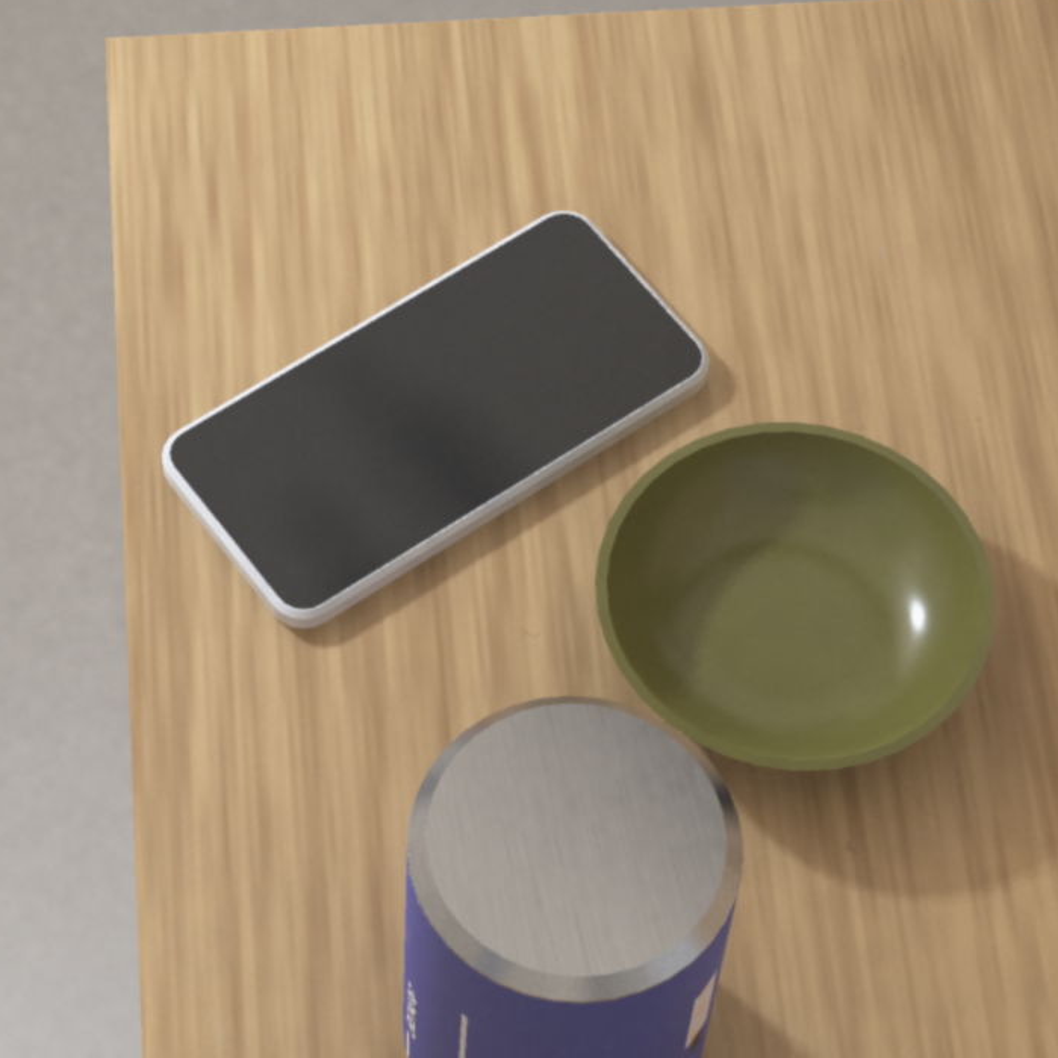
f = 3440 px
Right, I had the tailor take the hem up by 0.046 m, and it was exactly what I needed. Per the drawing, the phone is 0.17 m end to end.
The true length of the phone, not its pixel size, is 0.17 m.
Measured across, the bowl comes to 0.122 m.
